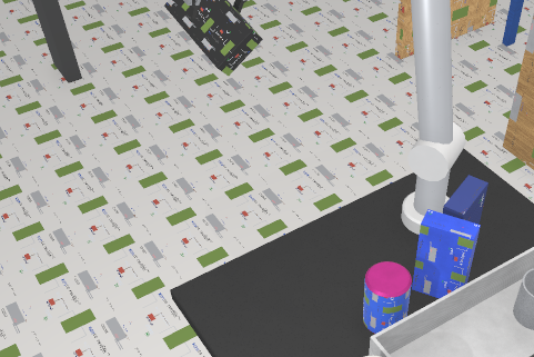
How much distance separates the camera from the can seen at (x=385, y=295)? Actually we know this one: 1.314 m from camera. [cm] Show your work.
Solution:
Distance: about 131.4 cm (given)
So the depth is 131.4 cm.
